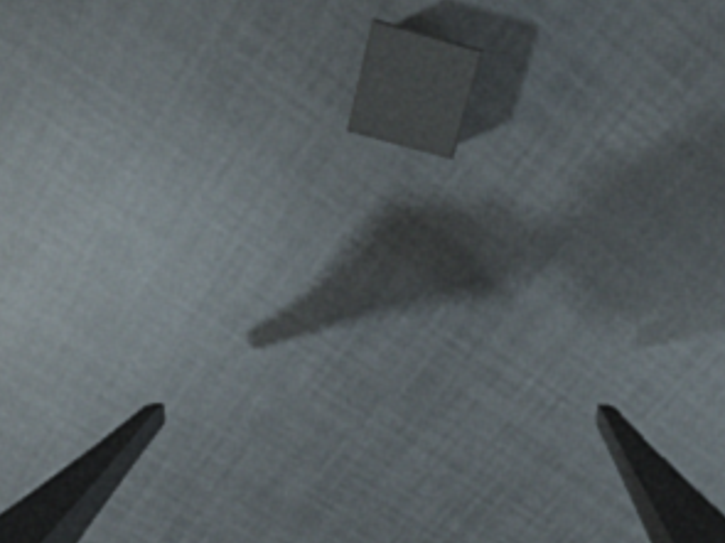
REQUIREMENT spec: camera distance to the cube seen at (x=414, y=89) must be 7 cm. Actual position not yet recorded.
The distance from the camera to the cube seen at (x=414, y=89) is 9 cm.
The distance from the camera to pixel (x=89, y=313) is 14 cm.
